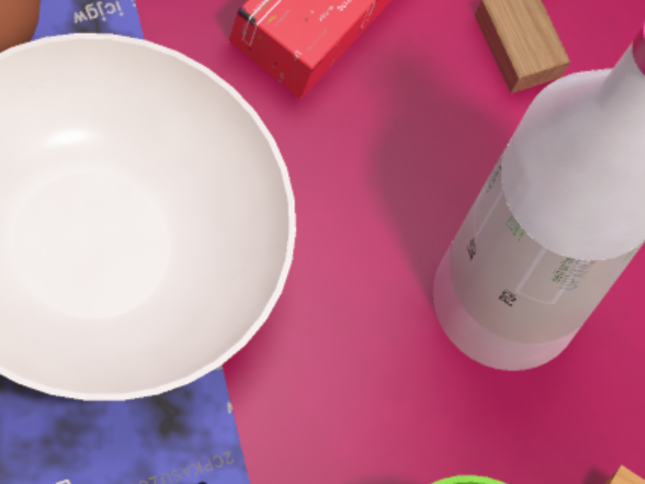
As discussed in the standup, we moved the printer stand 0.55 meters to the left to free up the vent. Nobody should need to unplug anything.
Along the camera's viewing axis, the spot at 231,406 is 1.3 meters out.
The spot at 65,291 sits 1.31 meters from the camera.
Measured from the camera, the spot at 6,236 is 1.31 meters away.
